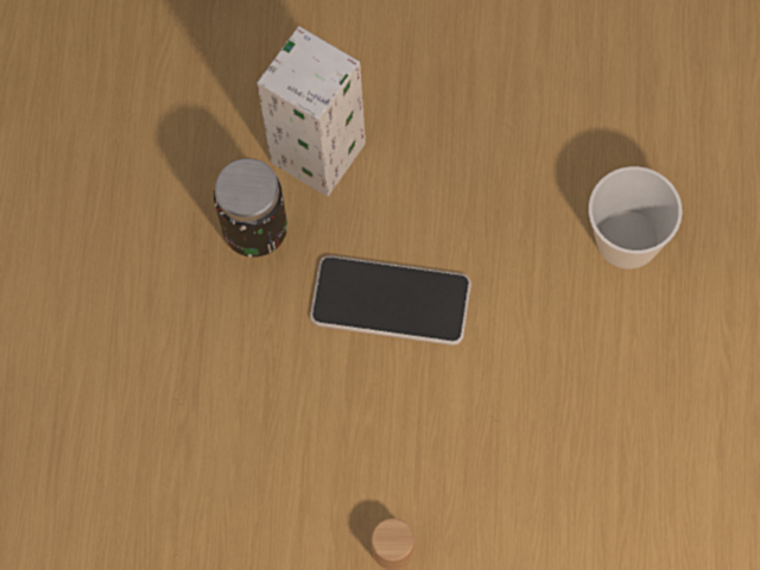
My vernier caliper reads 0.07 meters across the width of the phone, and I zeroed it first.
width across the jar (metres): 0.06
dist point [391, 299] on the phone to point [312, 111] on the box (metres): 0.23
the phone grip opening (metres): 0.07
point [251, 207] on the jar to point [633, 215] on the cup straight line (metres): 0.37
